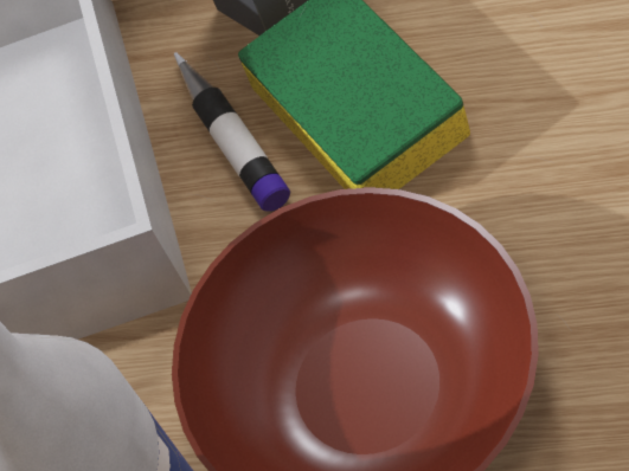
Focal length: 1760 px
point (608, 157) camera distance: 87.7 cm
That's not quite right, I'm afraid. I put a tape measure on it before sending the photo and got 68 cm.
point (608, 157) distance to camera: 68 cm
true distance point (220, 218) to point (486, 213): 10.6 cm
